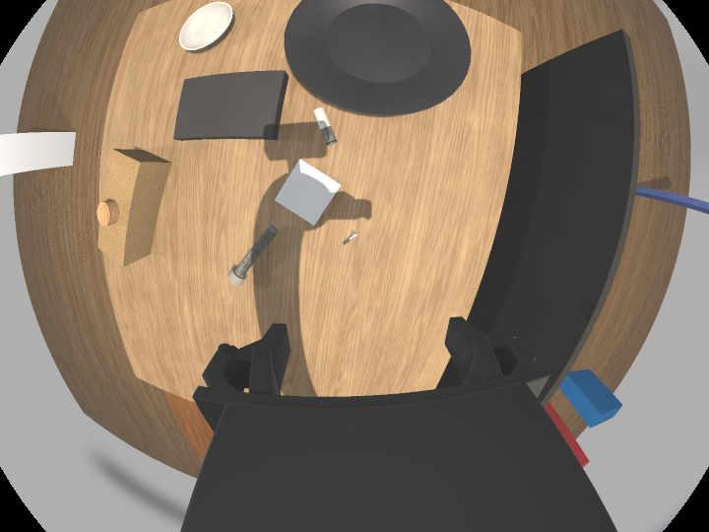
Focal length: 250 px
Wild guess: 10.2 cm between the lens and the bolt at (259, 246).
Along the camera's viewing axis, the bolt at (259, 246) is 32.5 cm out.
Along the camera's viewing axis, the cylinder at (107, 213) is 22.7 cm out.
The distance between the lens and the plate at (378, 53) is 25.3 cm.
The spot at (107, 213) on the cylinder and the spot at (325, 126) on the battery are 32.6 cm apart.
